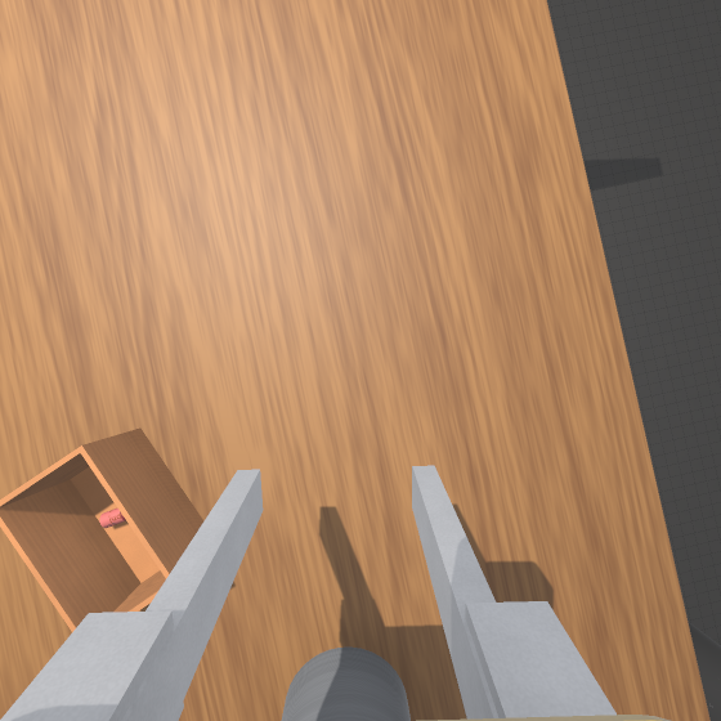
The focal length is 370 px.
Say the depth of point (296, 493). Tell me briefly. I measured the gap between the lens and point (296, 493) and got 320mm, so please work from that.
You said it's 320mm.

